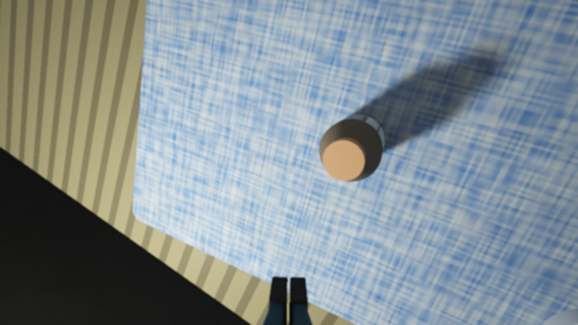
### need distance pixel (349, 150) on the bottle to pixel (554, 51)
Approx. 201 mm

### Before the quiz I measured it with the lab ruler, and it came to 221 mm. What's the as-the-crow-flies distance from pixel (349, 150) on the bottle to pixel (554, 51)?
221 mm

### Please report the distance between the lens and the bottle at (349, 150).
Approx. 219 mm

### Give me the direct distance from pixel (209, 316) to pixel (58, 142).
Approx. 491 mm

